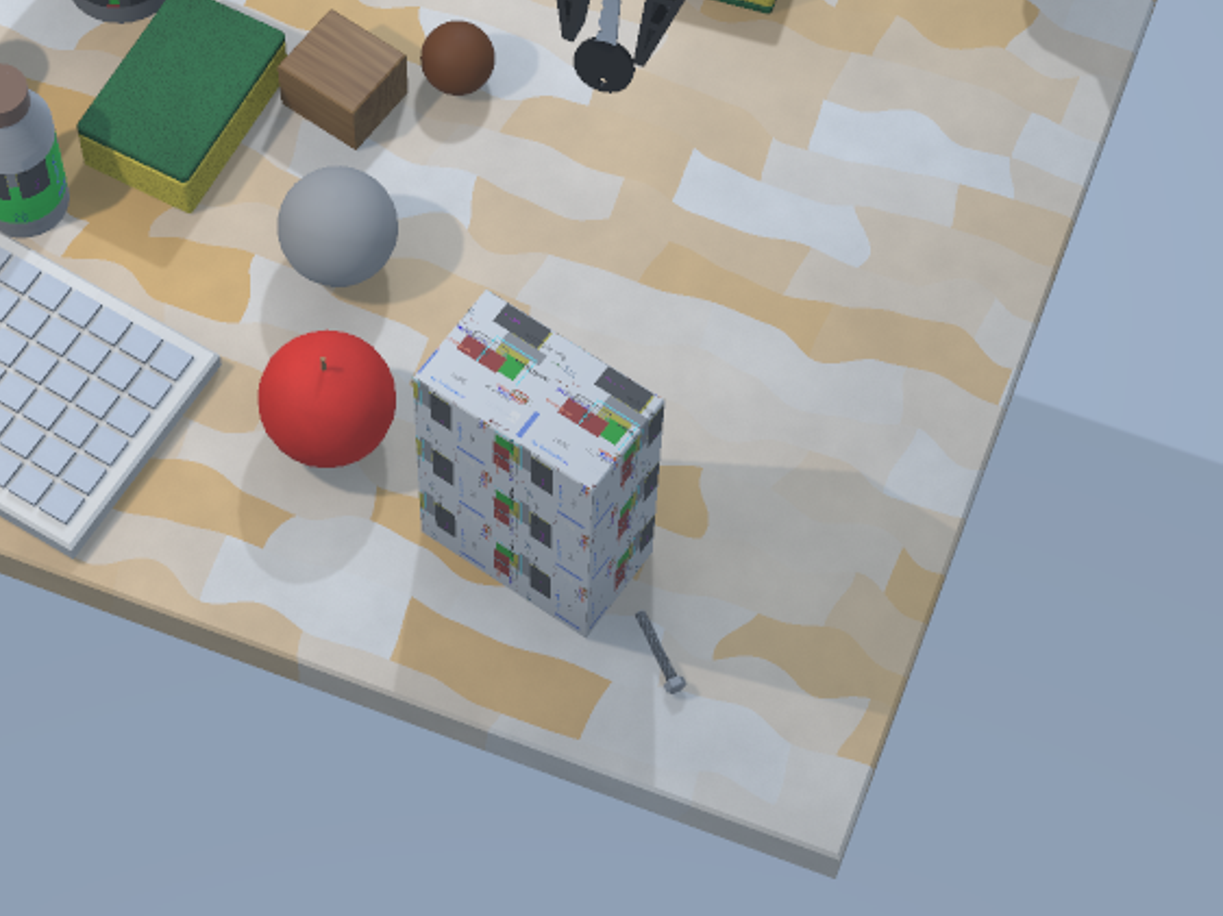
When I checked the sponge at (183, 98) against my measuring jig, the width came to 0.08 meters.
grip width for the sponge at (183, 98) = 0.08 meters
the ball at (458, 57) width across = 0.04 meters
